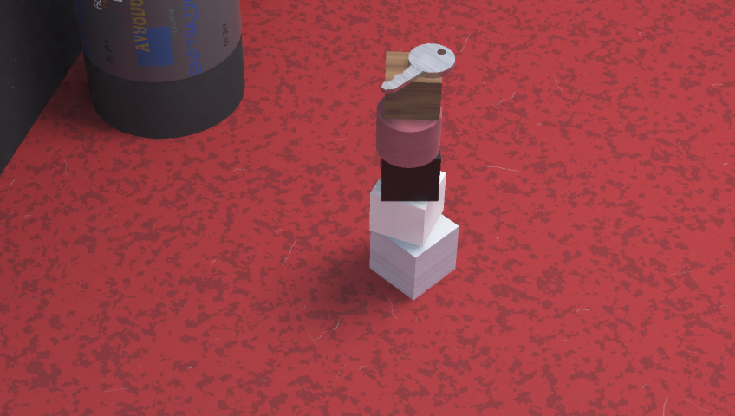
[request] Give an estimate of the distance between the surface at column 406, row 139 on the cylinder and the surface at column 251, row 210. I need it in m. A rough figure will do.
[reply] 0.14
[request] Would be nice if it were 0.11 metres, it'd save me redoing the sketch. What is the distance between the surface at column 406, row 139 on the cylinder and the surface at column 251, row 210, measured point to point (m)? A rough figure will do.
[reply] 0.14
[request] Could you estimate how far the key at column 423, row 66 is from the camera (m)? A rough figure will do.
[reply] 0.58
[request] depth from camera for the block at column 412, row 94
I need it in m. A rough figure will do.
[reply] 0.58
